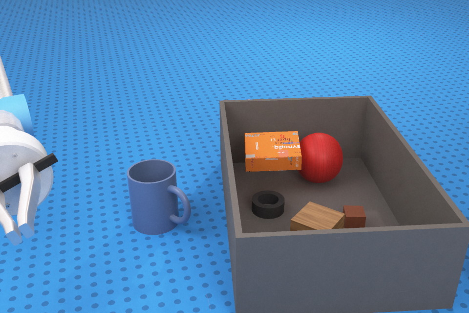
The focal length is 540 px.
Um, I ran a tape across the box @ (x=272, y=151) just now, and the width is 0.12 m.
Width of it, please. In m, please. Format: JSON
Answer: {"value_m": 0.12}
